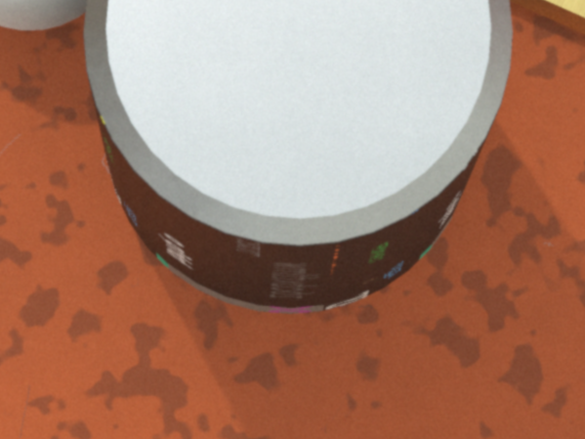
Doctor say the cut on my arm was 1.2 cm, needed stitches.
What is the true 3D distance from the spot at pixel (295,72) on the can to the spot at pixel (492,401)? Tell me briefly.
Just about 12.6 cm.
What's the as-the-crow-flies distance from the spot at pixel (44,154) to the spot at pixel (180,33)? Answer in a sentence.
I'd say 11.4 cm.
